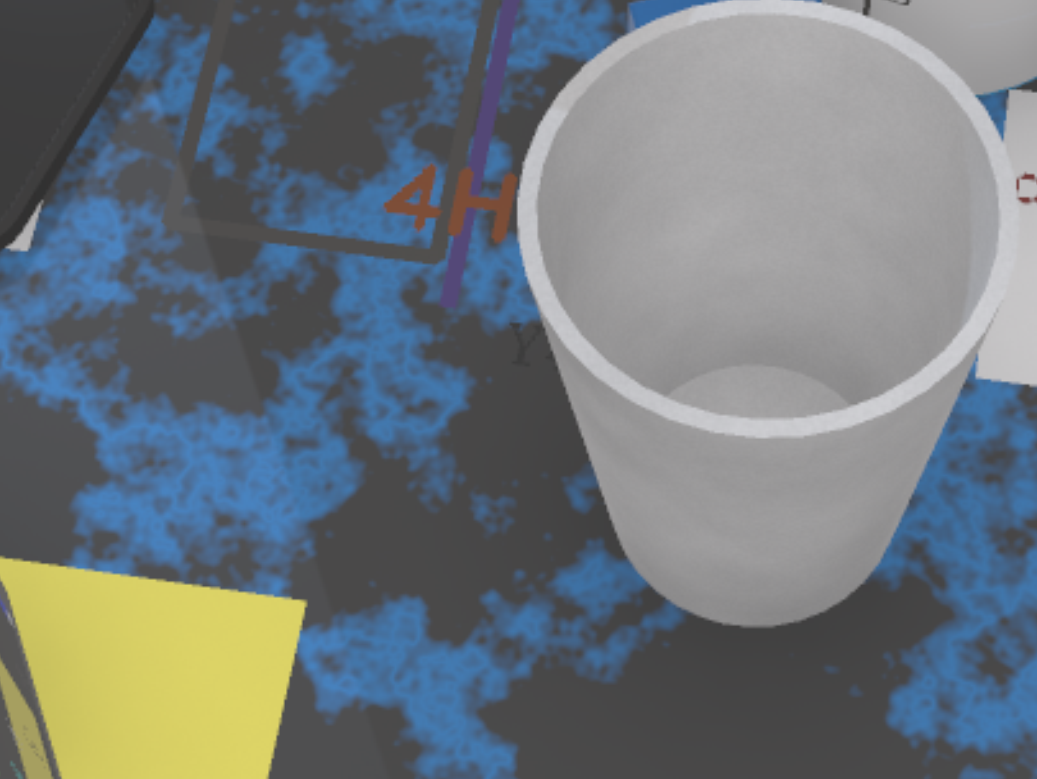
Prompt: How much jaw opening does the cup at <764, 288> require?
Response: 0.074 m

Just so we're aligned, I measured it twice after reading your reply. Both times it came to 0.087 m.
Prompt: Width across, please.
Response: 0.087 m

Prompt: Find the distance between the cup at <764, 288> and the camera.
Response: 0.632 m

